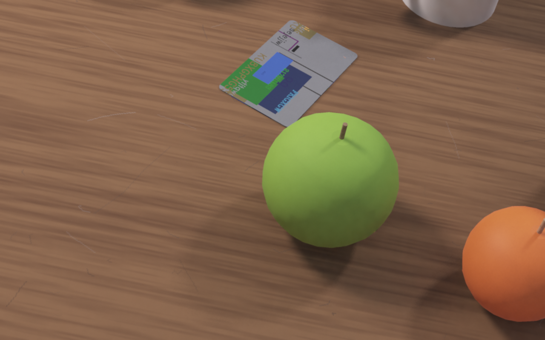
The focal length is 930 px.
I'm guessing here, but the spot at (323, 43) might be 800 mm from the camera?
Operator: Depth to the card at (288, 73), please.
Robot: About 594 mm
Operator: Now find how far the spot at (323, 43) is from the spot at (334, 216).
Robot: About 185 mm
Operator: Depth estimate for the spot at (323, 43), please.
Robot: About 616 mm
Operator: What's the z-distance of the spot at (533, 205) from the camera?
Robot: About 548 mm
